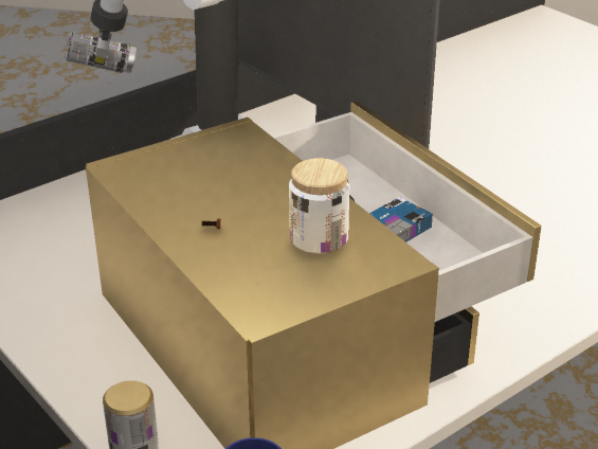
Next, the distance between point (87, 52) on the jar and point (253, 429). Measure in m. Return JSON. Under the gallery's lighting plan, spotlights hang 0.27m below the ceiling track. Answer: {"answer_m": 1.19}
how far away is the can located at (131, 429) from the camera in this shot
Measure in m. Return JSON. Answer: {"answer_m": 1.39}
